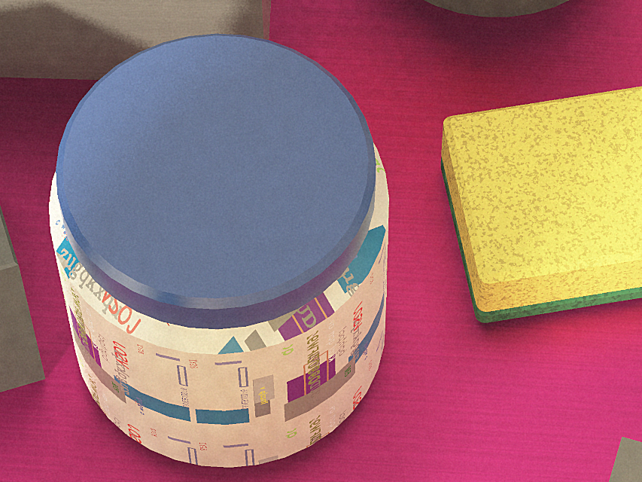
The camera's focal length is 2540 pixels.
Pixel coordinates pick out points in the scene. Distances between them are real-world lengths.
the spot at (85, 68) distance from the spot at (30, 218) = 2in
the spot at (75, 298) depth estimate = 26.2in
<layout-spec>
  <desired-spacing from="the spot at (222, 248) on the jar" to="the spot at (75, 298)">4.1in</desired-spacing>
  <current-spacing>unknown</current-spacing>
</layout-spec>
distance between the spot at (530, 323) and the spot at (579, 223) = 1.4in
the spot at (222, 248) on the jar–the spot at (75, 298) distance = 1.9in
